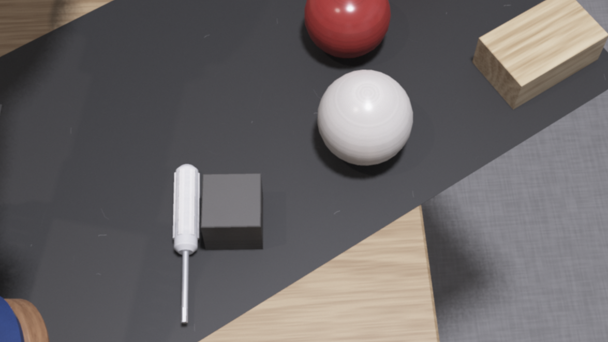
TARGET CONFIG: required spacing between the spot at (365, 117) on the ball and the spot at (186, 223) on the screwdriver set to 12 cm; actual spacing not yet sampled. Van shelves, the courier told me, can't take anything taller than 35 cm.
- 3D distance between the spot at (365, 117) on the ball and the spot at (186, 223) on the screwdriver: 14.1 cm
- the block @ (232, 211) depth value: 65.1 cm
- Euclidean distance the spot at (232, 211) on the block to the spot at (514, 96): 22.7 cm
